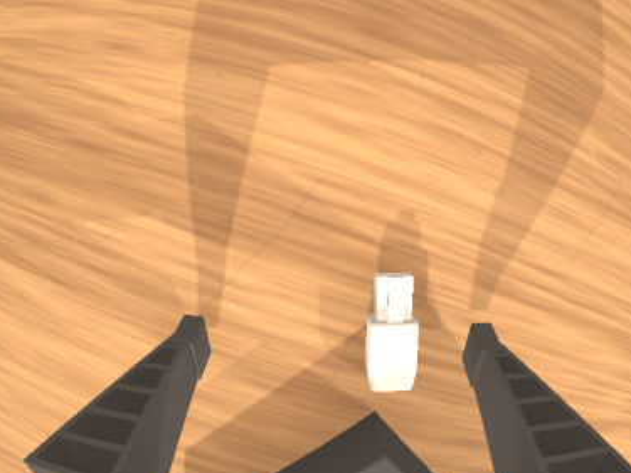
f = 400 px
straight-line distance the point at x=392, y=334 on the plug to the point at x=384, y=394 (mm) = 32
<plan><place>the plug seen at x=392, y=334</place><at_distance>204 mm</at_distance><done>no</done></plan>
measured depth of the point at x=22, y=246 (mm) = 135
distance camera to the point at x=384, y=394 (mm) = 139
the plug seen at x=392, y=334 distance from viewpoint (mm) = 123
